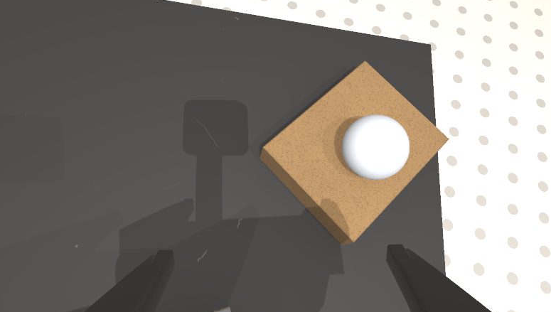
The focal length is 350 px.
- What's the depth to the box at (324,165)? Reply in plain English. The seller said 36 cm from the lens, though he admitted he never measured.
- 23 cm or so.
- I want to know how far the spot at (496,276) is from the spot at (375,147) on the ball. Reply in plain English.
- About 14.3 cm.
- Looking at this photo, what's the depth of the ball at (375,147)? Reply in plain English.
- Depth: 19.7 cm.
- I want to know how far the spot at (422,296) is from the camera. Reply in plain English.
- That's 9.8 cm.
